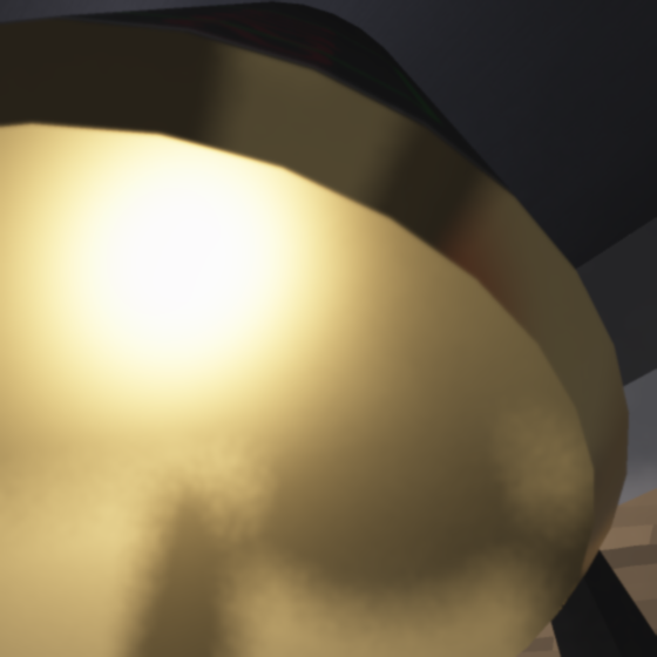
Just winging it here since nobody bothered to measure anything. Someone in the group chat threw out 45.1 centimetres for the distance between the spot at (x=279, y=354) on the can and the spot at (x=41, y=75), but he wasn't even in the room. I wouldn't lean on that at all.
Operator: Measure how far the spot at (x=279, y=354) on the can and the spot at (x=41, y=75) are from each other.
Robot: Roughly 1.8 centimetres in a straight line.
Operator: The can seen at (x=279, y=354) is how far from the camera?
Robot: The can seen at (x=279, y=354) sits about 3.1 centimetres away.
